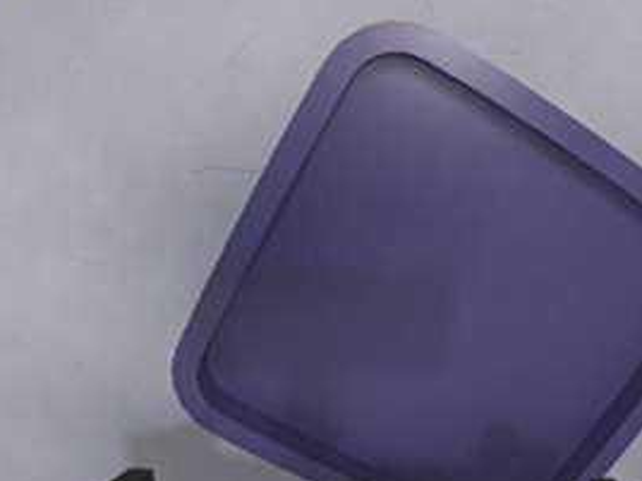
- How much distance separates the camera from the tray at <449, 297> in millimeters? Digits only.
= 143
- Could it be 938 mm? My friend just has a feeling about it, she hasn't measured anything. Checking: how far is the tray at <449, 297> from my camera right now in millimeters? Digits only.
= 143
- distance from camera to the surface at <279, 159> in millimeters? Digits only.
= 128
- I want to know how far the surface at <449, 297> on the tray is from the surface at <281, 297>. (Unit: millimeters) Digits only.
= 42
